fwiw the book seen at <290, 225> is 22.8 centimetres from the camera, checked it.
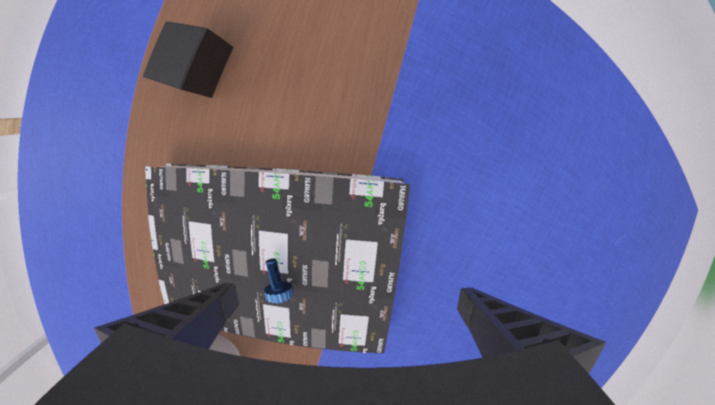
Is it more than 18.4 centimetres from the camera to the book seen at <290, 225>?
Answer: Yep
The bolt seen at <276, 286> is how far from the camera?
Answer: ~22.1 centimetres
